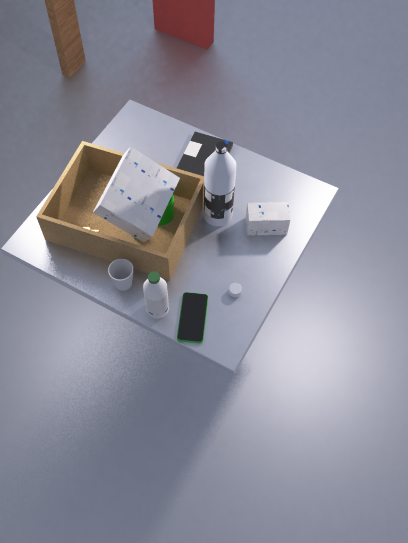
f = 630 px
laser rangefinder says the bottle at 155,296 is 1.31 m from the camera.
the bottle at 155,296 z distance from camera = 1.31 m
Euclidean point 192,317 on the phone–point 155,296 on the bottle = 0.12 m
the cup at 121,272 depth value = 1.44 m
